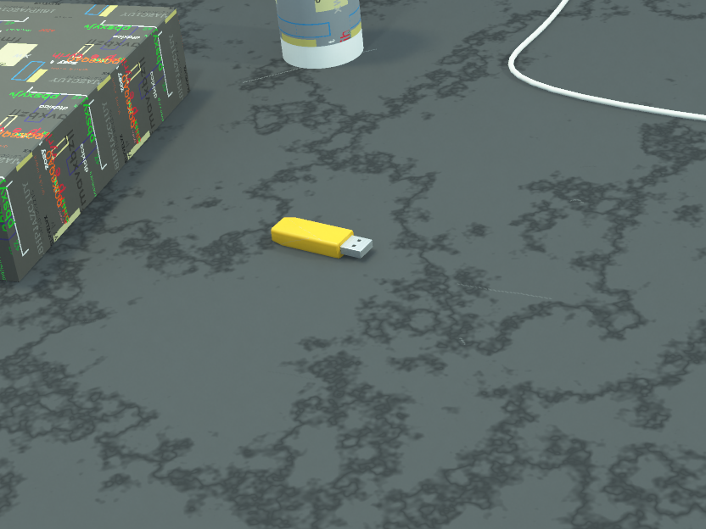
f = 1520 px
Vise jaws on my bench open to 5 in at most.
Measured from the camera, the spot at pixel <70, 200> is 32 in away.
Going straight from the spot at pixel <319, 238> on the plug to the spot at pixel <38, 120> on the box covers 7 in.
